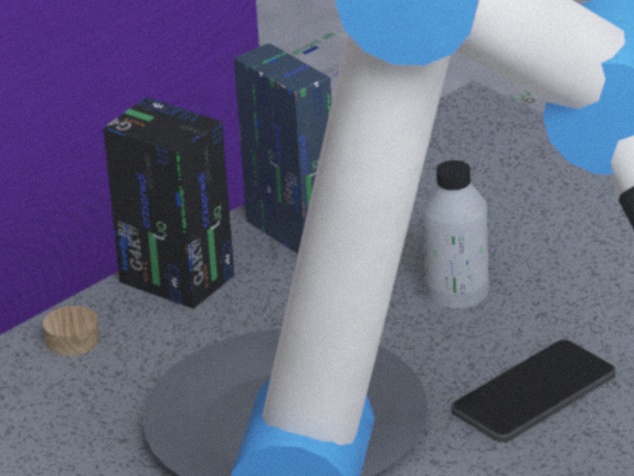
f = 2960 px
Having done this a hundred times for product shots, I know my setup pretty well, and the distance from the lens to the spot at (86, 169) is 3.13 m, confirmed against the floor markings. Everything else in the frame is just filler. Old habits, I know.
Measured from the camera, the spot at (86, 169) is 3.13 m away.
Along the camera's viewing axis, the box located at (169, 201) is 2.6 m out.
